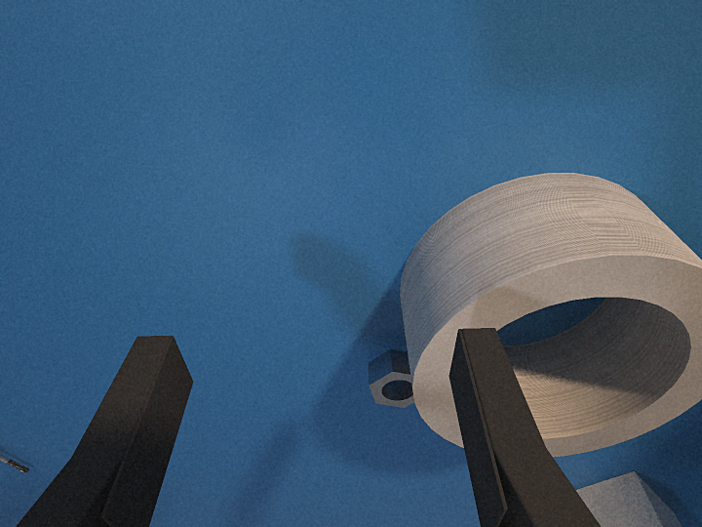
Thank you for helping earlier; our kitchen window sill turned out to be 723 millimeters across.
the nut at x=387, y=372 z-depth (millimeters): 205
